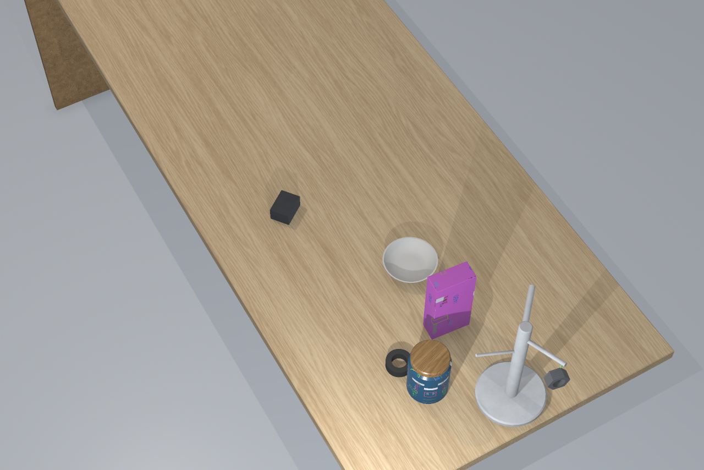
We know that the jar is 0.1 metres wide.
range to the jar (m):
2.9
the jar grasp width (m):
0.1
